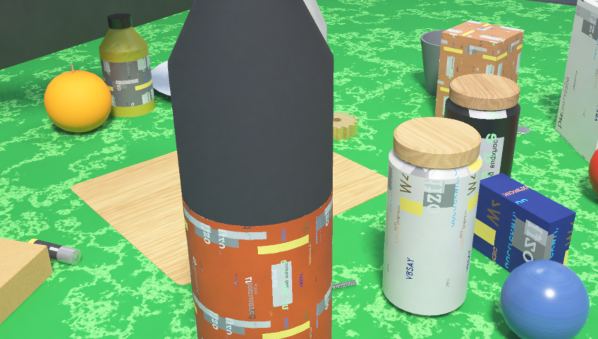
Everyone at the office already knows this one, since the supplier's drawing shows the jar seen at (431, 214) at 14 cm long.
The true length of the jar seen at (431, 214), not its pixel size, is 14 cm.
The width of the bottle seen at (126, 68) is 6 cm.
